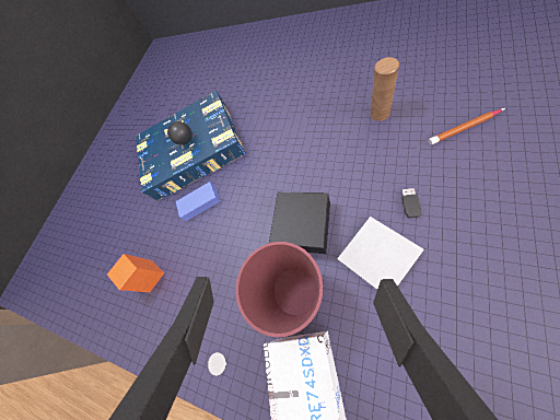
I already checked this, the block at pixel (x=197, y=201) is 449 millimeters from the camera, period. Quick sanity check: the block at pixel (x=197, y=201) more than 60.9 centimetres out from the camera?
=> Nope
